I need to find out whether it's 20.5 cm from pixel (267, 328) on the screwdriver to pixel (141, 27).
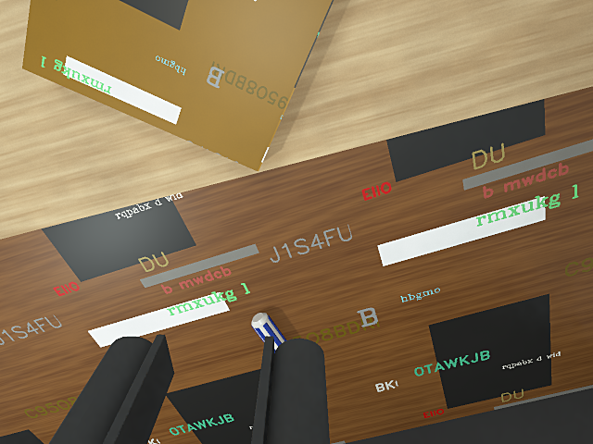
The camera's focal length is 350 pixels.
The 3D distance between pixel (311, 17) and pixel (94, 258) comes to 27.1 cm.
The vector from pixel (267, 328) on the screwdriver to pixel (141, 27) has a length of 26.2 cm.
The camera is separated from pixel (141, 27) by 21.9 cm.
